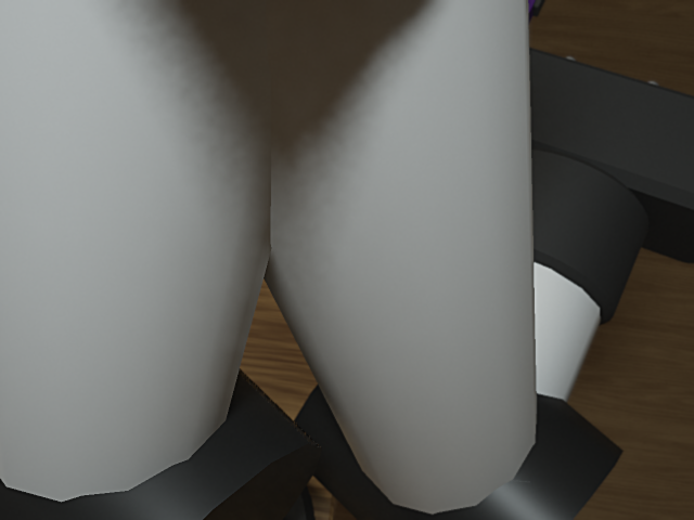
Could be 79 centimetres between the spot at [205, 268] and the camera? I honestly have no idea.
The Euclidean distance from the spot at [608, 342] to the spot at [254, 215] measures 123 centimetres.
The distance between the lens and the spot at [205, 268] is 14 centimetres.
